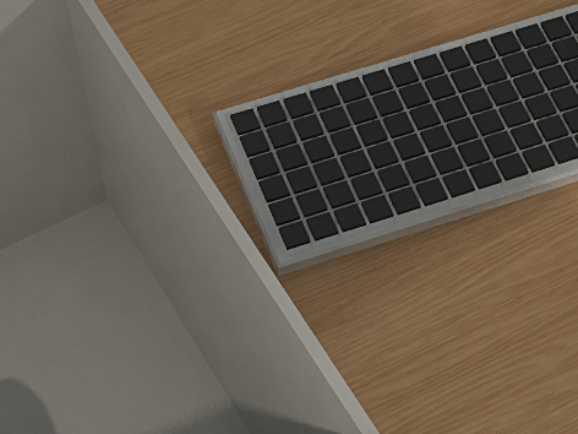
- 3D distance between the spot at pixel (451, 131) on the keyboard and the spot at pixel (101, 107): 25.3 cm
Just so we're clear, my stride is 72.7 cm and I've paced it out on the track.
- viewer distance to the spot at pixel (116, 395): 91.4 cm
